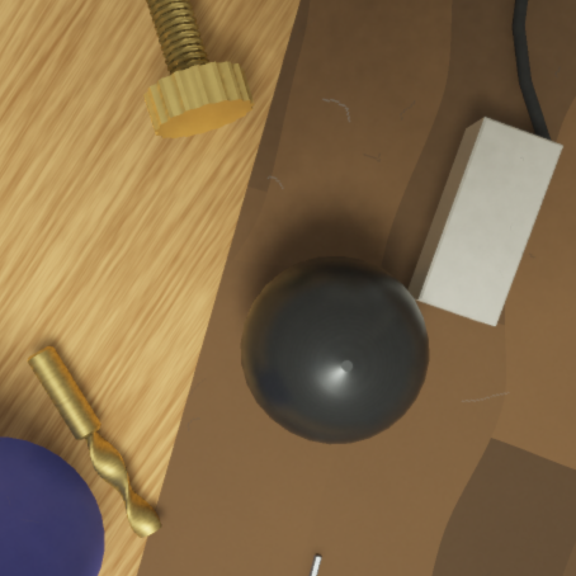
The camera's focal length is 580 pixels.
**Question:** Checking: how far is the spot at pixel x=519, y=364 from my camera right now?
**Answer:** Close to 24.5 cm.

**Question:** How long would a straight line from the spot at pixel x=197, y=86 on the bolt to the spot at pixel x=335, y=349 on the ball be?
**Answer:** Somewhere around 10 cm.

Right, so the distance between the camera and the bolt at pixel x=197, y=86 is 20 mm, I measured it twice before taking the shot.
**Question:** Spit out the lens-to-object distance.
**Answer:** It looks closer to 19.6 cm, so I'd double-check that 20 mm.

